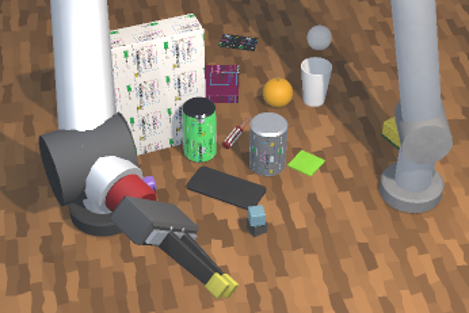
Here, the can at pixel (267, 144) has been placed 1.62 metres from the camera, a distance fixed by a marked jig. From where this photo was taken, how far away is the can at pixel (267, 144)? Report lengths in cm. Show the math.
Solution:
Distance from the camera ≈ 162.0 cm (as stated)
Answer: 162.0 cm
